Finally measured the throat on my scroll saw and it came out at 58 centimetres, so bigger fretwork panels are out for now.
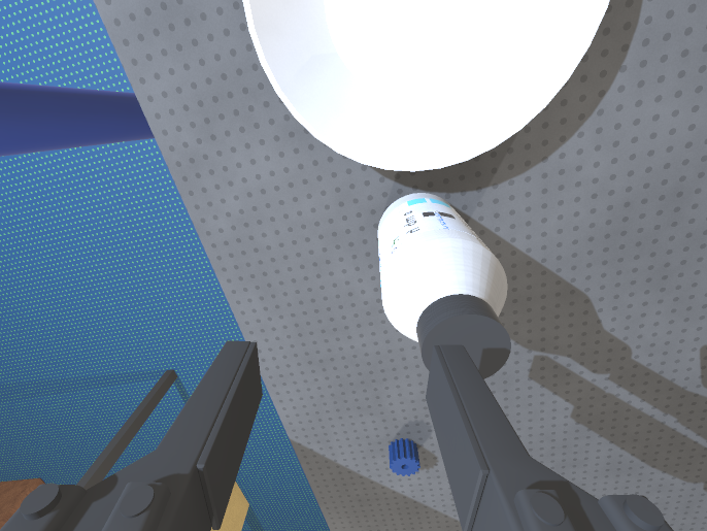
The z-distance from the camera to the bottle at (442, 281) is 12.4 centimetres.
